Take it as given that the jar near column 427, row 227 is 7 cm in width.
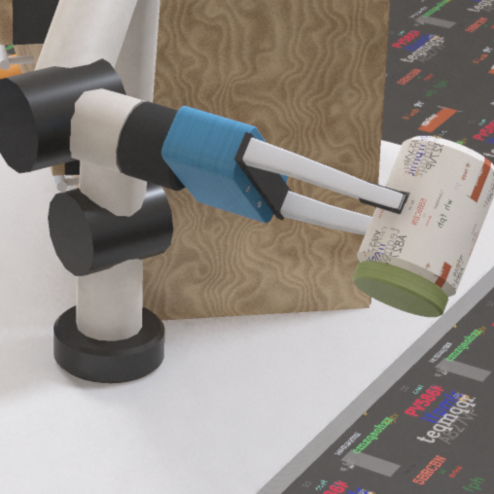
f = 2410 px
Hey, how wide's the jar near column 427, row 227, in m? 0.07 m wide.
